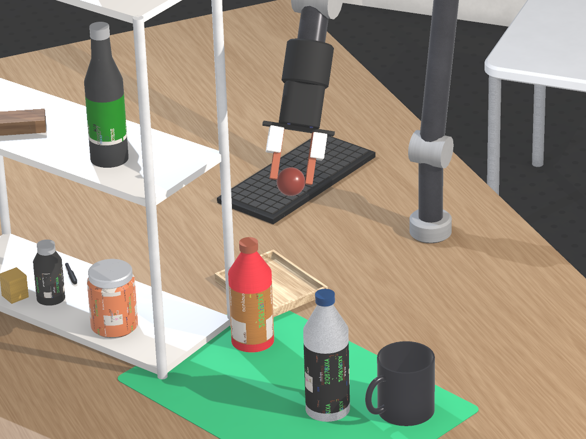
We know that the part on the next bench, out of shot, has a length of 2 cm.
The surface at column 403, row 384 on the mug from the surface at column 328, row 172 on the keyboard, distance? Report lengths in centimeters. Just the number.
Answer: 78
